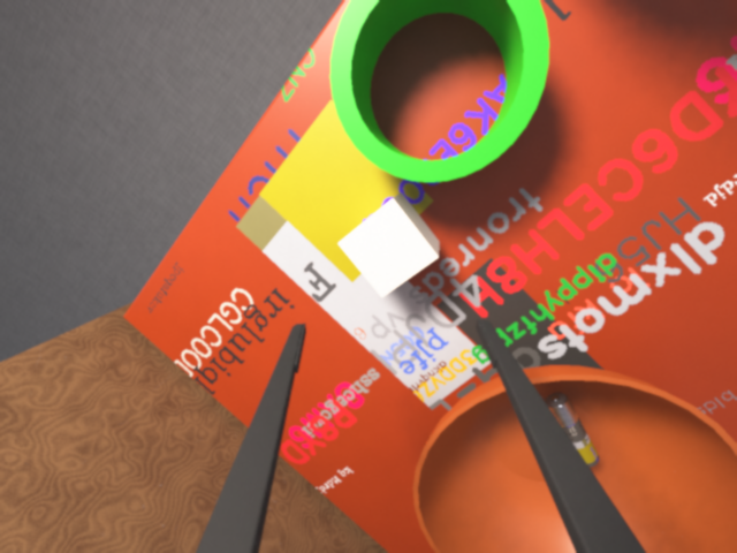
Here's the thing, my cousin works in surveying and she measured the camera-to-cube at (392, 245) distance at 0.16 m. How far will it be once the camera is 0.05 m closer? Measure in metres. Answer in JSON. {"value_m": 0.11}
